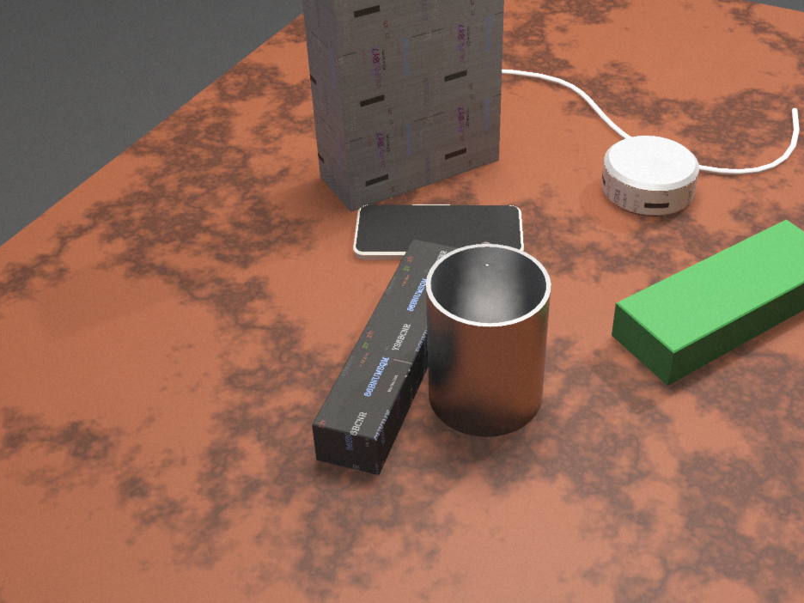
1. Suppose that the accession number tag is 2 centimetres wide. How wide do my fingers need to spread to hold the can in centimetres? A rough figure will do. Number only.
8
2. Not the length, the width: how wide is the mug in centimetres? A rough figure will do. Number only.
8
